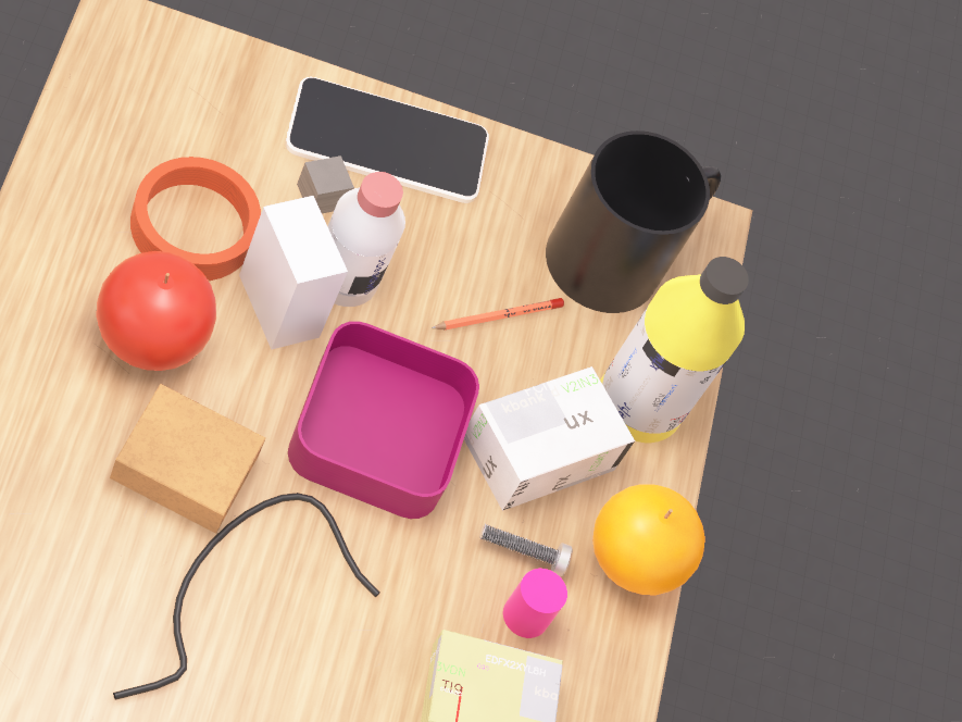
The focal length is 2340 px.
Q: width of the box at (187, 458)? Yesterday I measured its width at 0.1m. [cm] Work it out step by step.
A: Actual size = 10.0 cm (as stated)
No estimate is needed, so the answer is 10.0 cm.
